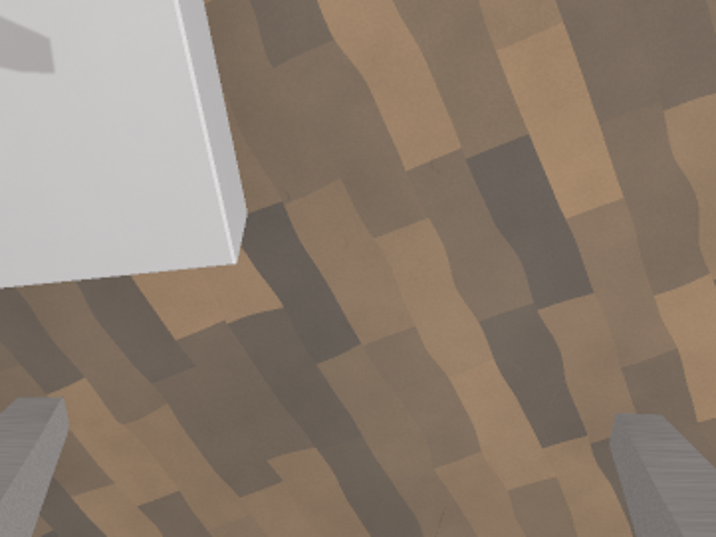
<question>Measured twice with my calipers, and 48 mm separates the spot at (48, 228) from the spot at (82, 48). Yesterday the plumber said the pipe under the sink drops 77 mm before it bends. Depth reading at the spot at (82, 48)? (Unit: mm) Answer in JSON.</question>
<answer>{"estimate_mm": 171}</answer>
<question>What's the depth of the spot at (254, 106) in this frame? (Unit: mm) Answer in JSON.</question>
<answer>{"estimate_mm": 208}</answer>
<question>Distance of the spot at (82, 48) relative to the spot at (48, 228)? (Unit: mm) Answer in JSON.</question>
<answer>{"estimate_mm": 48}</answer>
